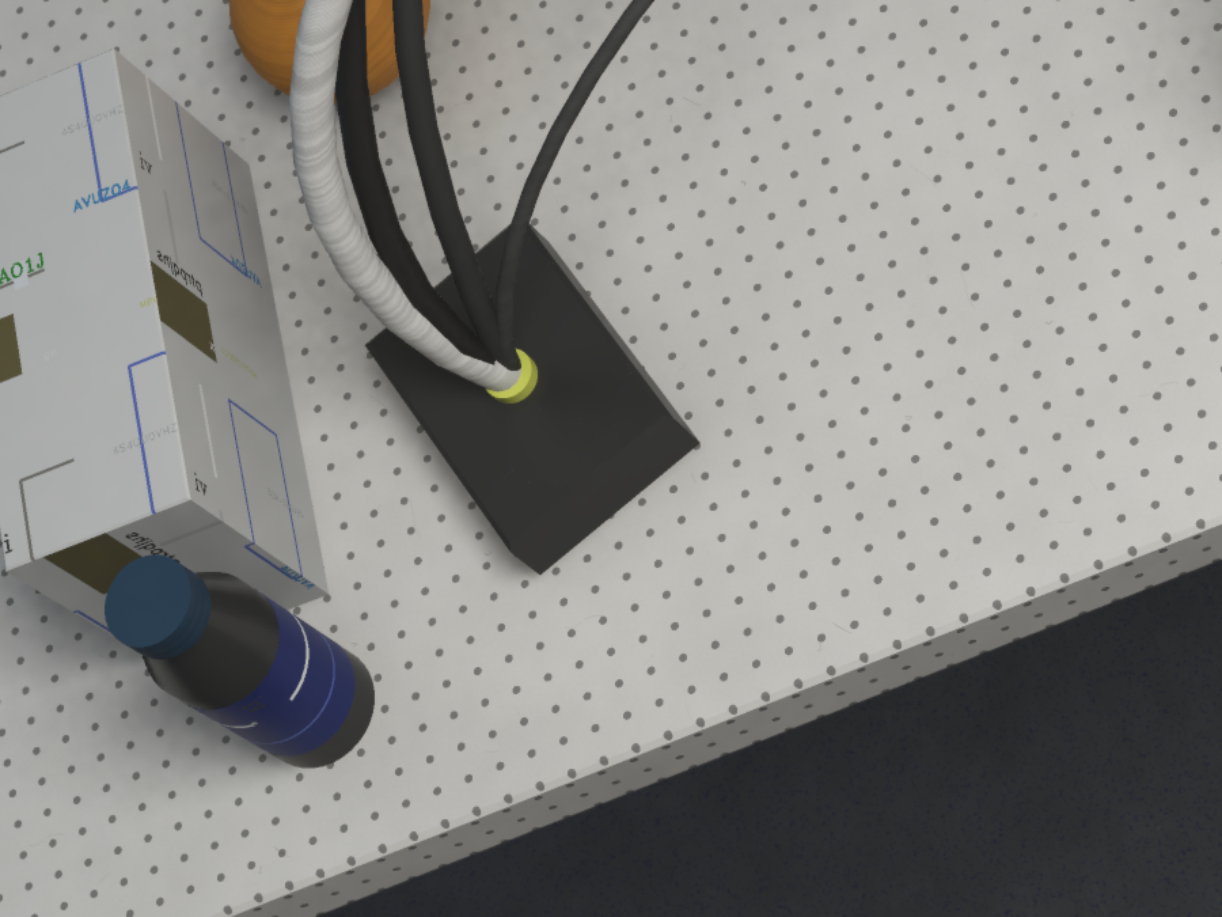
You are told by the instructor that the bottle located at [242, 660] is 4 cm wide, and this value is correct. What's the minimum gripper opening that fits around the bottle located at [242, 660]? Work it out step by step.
True size = 4.0 cm (given)
No estimate is needed, so the answer is 4.0 cm.
